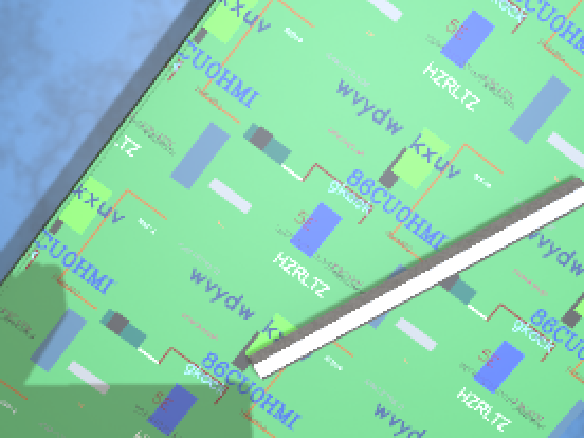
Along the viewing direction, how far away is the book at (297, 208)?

The depth of the book at (297, 208) is 10.4 inches.

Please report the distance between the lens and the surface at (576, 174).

Seen from the camera, the surface at (576, 174) lies at a depth of 10.5 inches.

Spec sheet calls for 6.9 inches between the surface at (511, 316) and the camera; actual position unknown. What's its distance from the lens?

In camera coordinates, the surface at (511, 316) has a depth of 10.7 inches.

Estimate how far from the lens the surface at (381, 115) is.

Along the camera's viewing axis, the surface at (381, 115) is 10.3 inches out.

